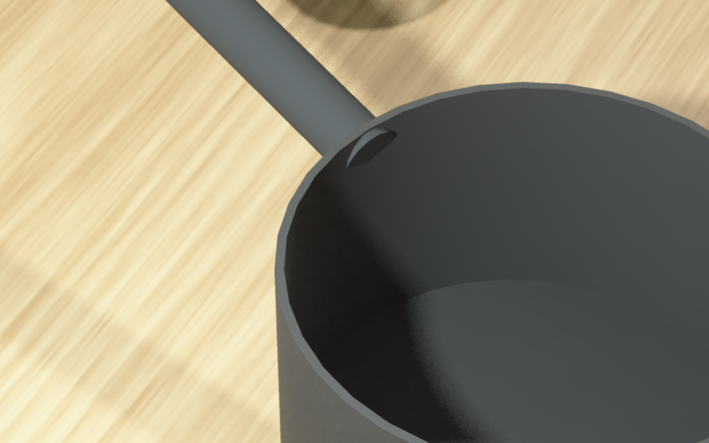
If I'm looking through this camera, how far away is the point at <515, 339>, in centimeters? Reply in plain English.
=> The camera is separated from the point at <515, 339> by 91.7 centimeters.
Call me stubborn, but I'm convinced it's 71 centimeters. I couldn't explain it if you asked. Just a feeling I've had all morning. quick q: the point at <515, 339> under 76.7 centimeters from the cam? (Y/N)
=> N.
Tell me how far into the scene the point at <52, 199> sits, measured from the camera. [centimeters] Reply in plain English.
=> The depth of the point at <52, 199> is 96.5 centimeters.
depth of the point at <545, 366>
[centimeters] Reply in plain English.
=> The distance between the lens and the point at <545, 366> is 90.8 centimeters.
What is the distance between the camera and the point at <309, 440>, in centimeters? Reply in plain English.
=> Relative to the camera, the point at <309, 440> sits at a depth of 81.3 centimeters.
